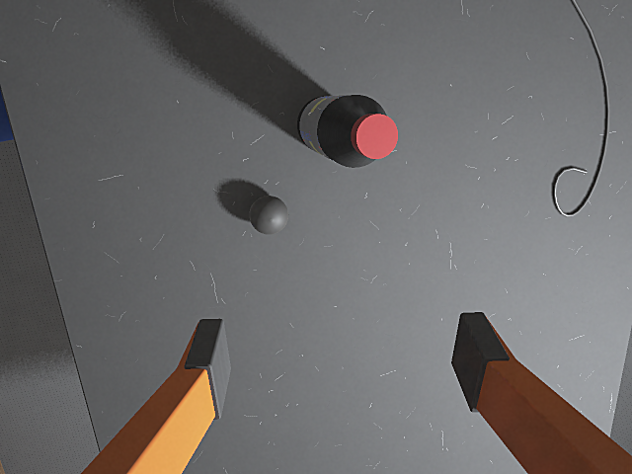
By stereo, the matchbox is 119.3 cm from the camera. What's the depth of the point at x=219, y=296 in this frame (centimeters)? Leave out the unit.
47.2
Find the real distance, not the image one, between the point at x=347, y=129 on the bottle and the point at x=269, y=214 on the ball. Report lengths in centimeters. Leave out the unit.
13.9
